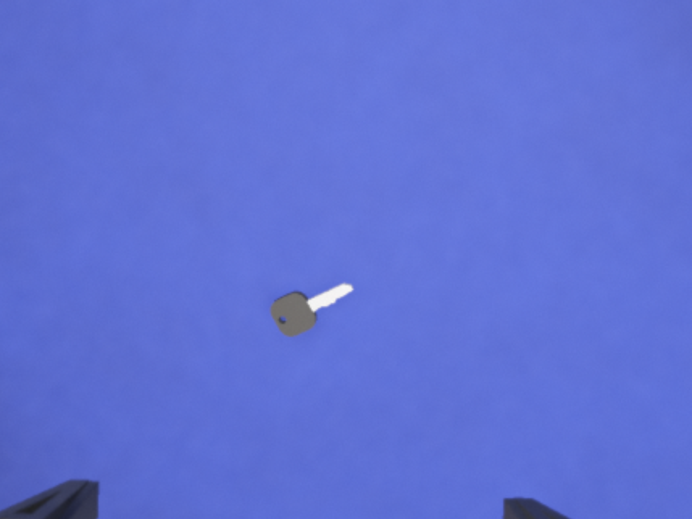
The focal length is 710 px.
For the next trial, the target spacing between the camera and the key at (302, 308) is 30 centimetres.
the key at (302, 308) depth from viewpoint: 35.1 centimetres.
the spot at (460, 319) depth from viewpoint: 34.3 centimetres.
